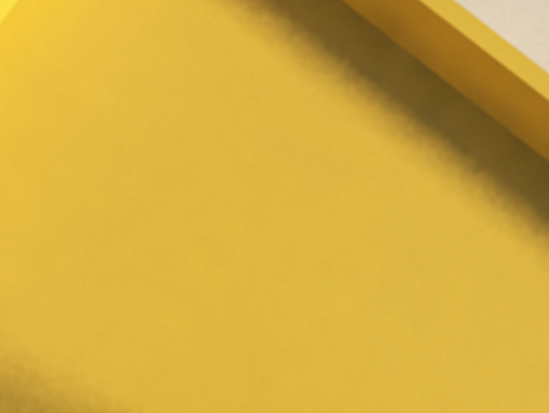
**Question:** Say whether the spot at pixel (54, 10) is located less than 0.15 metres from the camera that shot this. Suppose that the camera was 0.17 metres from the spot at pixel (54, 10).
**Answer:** No.

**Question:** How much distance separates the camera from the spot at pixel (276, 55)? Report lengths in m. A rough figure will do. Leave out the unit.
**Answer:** 0.17

